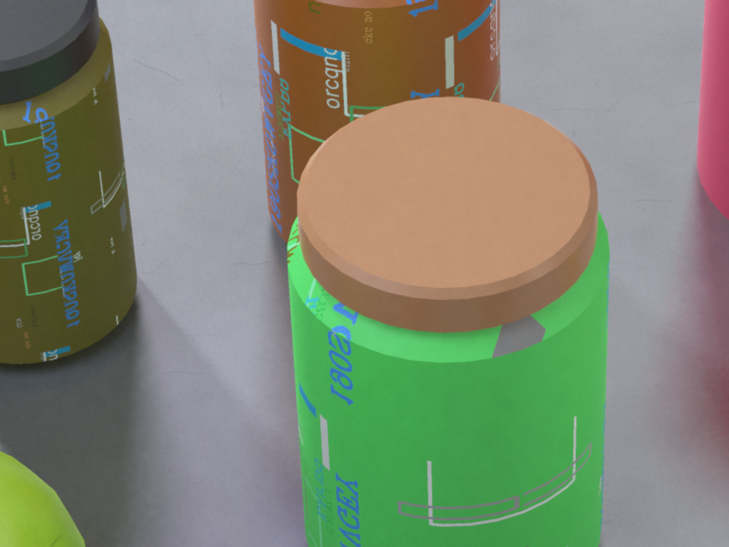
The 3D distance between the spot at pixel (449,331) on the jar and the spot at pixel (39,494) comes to 11.5 cm.
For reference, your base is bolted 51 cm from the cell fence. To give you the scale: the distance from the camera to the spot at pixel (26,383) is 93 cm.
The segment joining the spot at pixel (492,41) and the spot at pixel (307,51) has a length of 5.6 cm.
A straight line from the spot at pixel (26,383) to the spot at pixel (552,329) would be 20.4 cm long.
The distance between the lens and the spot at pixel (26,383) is 93 cm.
